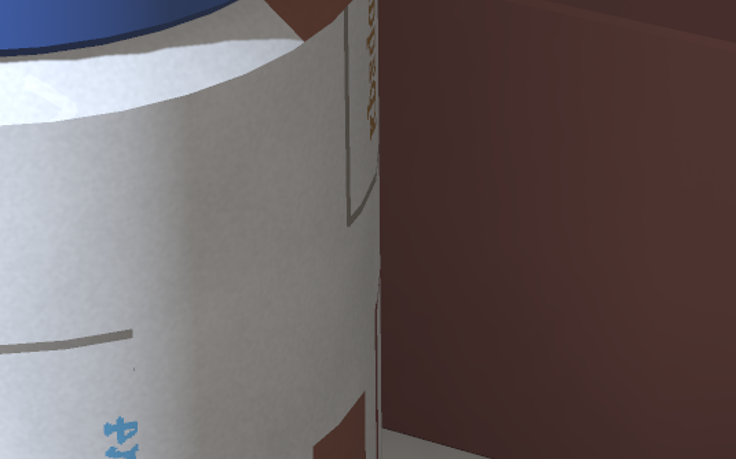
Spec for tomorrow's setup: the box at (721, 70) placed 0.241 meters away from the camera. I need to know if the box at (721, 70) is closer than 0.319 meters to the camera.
no
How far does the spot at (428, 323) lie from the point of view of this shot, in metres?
0.486 meters
